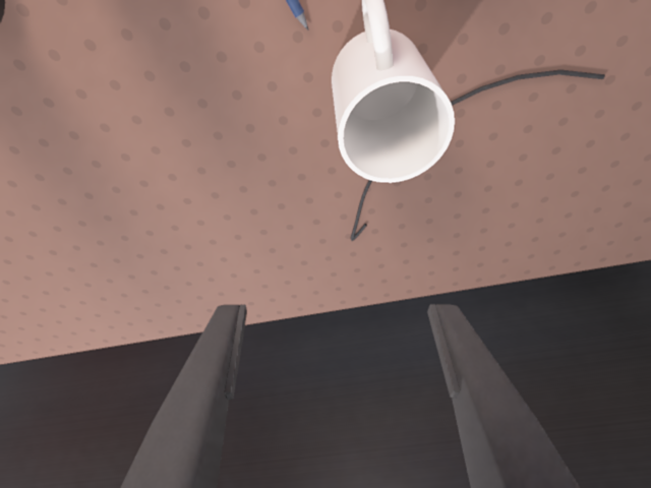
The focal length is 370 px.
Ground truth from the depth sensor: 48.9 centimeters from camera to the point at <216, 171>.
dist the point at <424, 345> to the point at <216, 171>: 65.8 centimeters
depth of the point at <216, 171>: 48.9 centimeters
